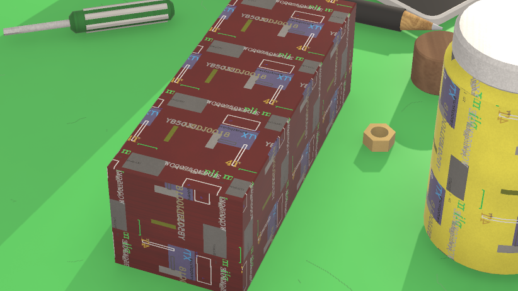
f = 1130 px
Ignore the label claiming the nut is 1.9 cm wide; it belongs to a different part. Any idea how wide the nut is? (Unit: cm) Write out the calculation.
Distance ≈ 64.9 cm
Opposite edges: (363, 137), (394, 137)
Apparent span = 394 - 363 = 31 px
Real span = distance * apparent span / focal length = 64.9 * 31 / 1130 = 1.8 cm
